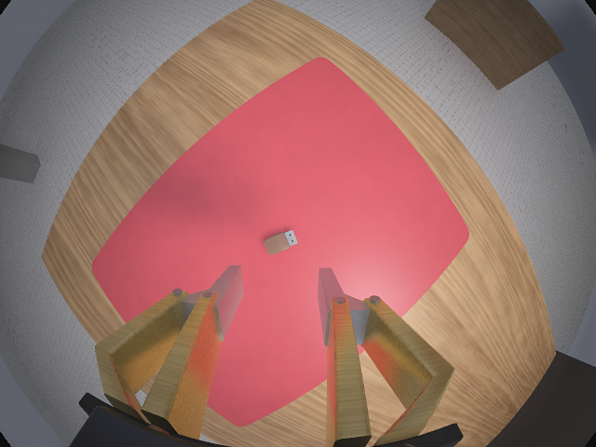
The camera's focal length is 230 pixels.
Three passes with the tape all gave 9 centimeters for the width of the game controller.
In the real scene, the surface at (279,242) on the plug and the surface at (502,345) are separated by 43.9 centimeters, point to point.
